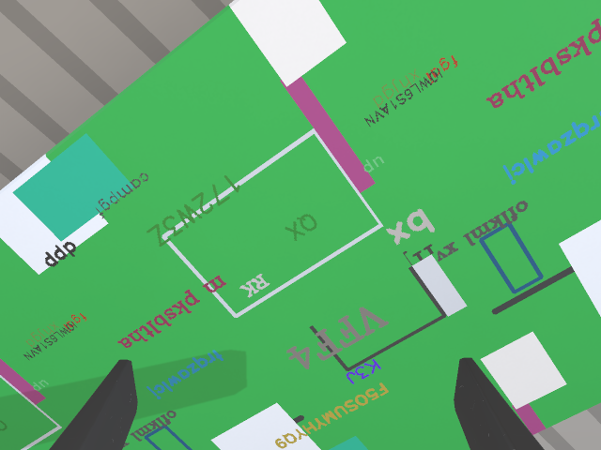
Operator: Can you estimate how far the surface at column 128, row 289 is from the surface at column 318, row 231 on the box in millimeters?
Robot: Roughly 58 millimeters.
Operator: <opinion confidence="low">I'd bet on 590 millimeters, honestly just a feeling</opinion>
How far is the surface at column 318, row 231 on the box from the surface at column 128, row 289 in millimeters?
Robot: approx 58 millimeters
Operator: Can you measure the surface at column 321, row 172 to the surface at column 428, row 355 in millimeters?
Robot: I'd say 68 millimeters.
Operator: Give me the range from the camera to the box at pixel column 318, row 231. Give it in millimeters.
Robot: Its depth is about 141 millimeters.
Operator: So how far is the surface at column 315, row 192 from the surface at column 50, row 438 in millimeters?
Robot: approx 124 millimeters
